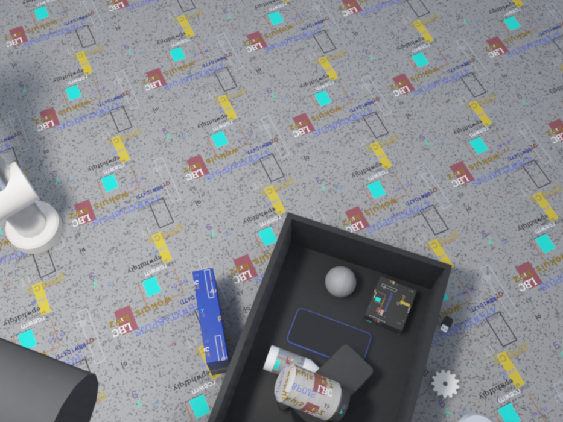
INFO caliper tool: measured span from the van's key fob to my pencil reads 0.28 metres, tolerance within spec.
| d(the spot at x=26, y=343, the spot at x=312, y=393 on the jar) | 0.54 metres |
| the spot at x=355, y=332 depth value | 1.233 metres |
